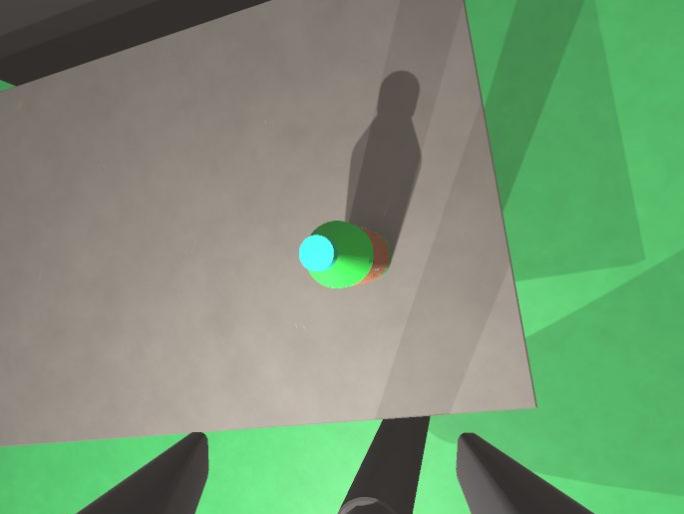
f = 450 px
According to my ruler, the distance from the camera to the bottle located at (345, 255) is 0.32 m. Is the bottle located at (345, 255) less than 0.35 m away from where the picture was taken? yes
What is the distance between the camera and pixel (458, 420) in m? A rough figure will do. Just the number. 0.98
